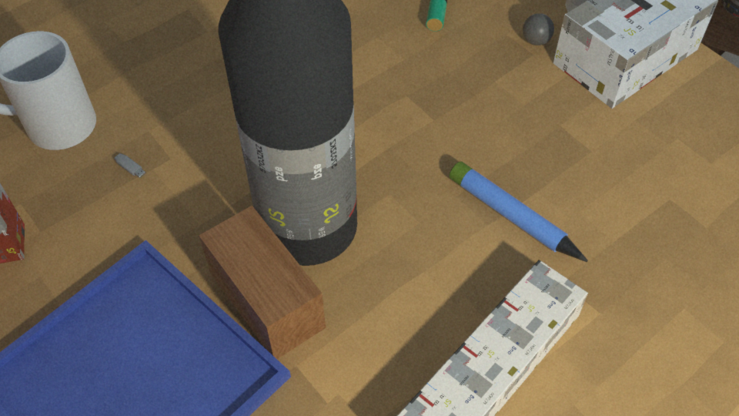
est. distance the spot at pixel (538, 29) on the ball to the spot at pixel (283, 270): 15.1 in
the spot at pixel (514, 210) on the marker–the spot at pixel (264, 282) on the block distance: 9.1 in
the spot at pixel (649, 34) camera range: 31.4 in
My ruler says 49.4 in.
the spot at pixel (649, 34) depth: 49.4 in
